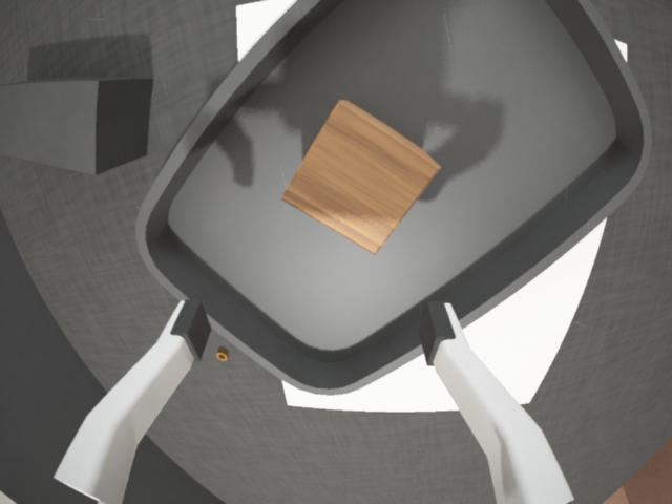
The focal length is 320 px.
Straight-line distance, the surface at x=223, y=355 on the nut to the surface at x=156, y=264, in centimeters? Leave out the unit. 11
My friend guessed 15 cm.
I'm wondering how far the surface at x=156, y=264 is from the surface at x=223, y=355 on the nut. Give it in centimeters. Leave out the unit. 11
